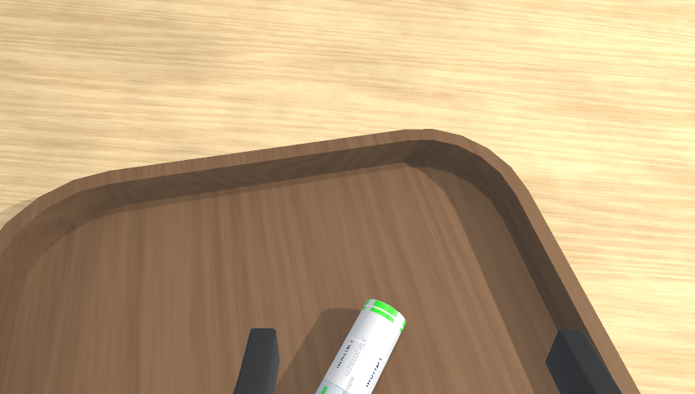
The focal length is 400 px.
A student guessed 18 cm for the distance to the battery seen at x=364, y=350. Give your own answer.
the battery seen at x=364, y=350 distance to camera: 15 cm.
